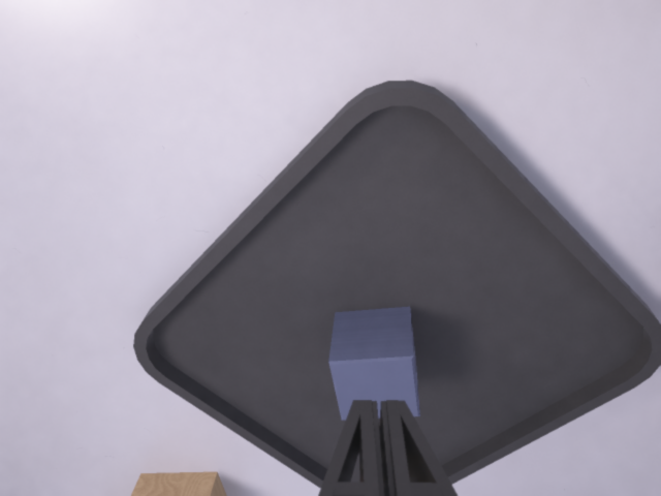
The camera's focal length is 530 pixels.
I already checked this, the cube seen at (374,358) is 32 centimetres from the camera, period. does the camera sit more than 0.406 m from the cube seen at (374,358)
no
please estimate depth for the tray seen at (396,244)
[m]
0.336
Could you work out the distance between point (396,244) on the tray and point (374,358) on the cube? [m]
0.073
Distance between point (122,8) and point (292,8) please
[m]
0.092
